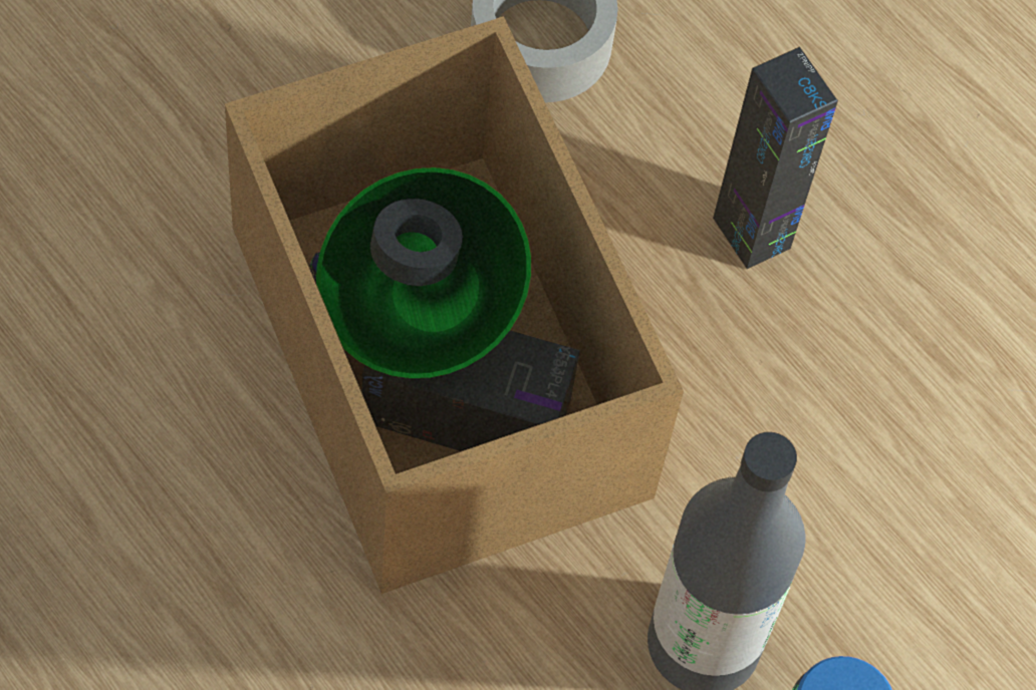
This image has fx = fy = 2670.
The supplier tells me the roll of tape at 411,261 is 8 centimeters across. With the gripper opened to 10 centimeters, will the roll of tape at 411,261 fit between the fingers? Yes.
